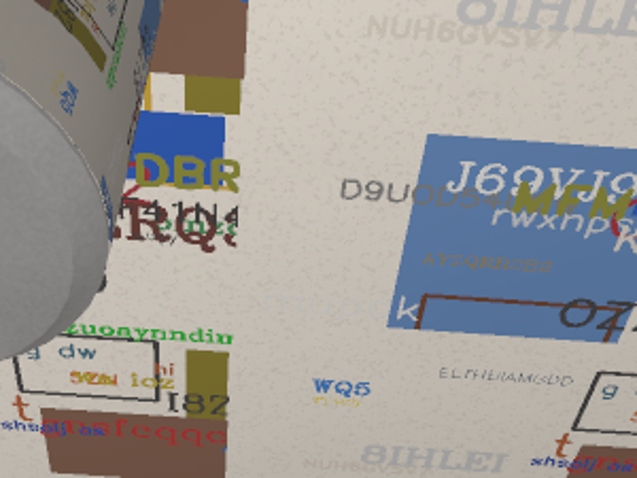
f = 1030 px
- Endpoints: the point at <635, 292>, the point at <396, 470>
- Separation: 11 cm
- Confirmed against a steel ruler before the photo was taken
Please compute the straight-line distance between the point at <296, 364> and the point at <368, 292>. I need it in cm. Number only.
3.9
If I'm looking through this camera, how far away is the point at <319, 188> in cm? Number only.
25.9
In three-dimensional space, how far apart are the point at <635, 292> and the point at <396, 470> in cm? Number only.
11
